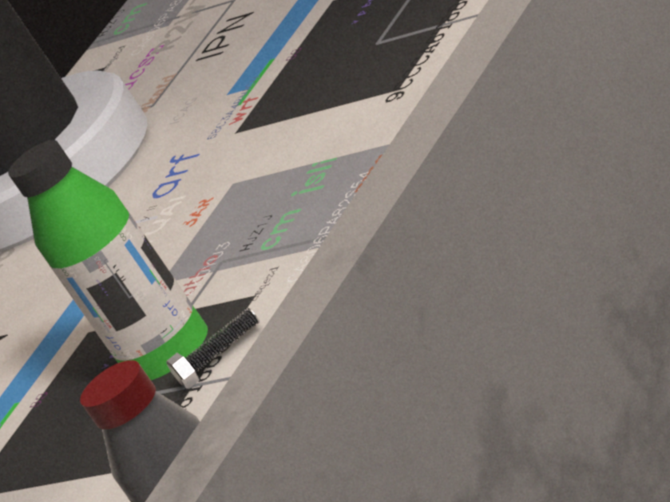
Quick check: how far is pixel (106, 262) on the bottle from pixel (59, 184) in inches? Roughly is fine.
It comes to 2 inches.
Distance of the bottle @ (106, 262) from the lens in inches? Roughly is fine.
Depth: 65 inches.
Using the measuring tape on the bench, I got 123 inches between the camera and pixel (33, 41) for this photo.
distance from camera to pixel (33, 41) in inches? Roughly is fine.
I'll go with the given 123 inches.
